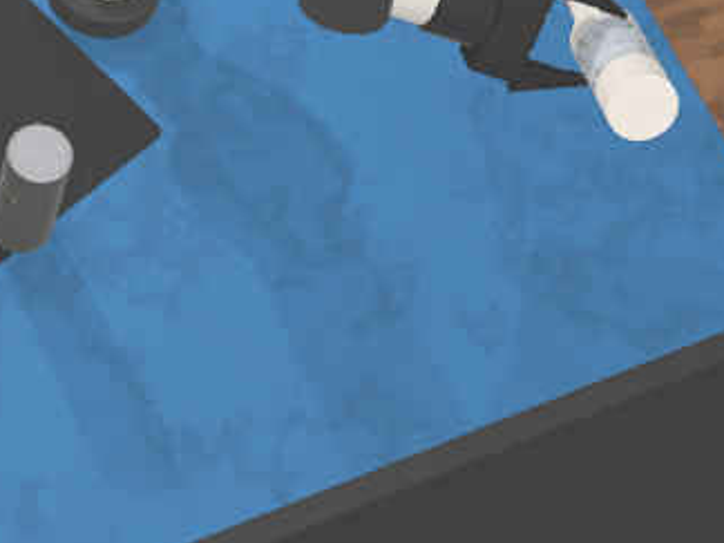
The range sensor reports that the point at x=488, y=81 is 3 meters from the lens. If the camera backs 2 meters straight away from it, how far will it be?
5 meters

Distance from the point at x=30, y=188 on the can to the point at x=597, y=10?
0.47 meters

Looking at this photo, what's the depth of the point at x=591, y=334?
2.92 meters

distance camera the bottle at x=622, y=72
2.8 meters

